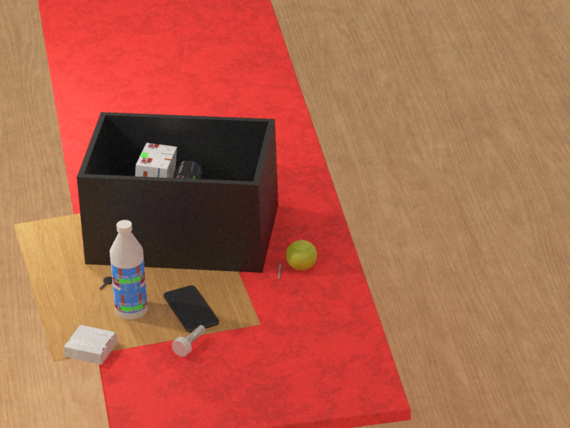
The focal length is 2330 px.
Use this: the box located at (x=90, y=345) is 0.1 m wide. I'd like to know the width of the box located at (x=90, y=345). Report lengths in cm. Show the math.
Actual size = 10.0 cm (as stated)
No estimate is needed, so the answer is 10.0 cm.
